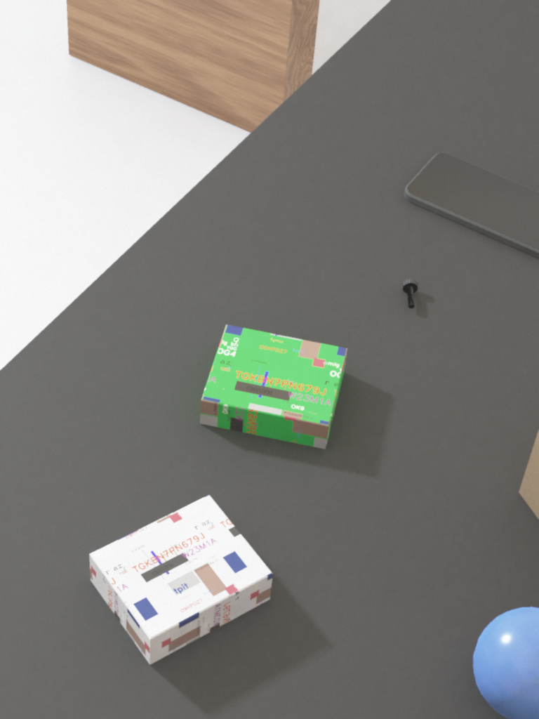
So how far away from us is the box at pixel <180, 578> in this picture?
84 centimetres.
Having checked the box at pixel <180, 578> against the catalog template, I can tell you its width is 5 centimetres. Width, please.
5 centimetres.
